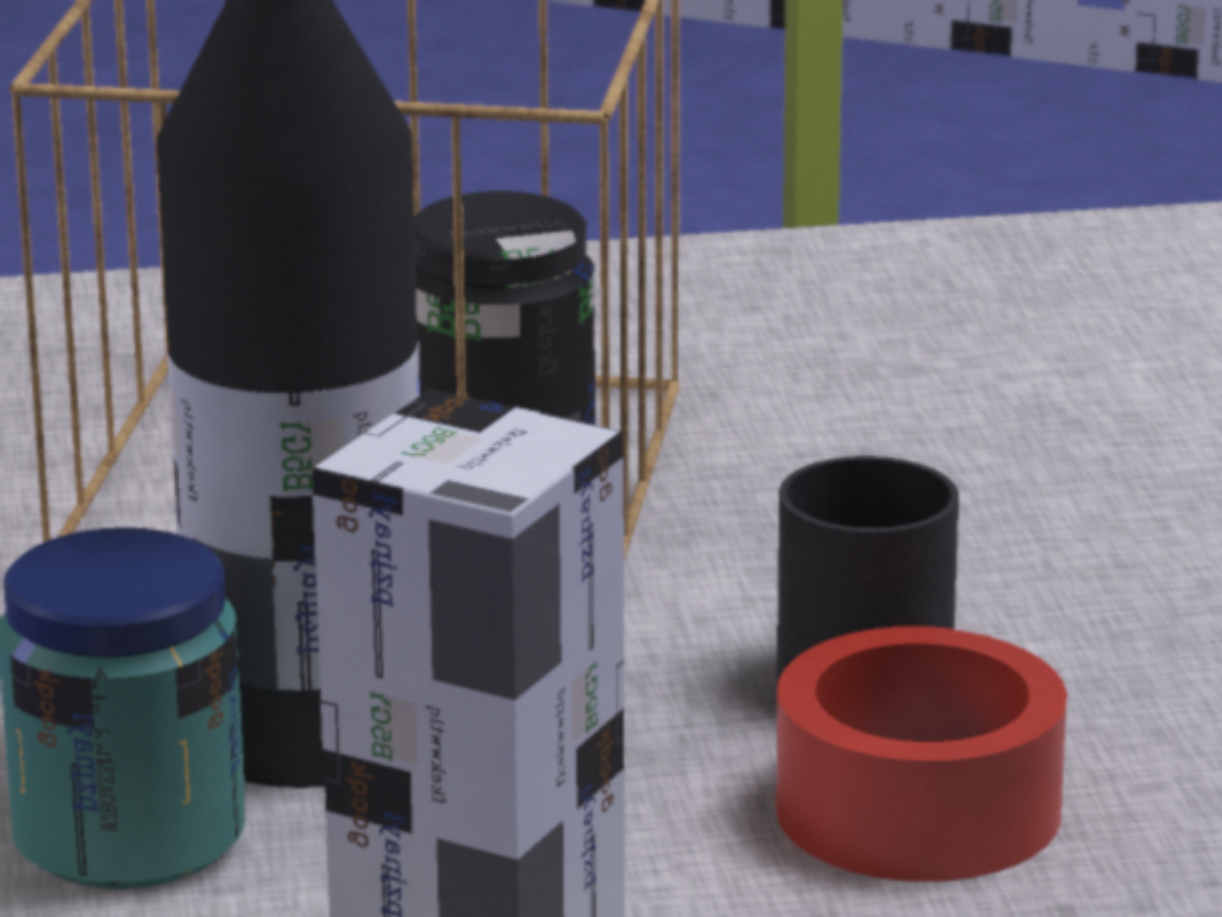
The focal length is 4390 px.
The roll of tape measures 0.1 meters across.
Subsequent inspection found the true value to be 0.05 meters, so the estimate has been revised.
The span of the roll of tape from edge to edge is 0.05 meters.
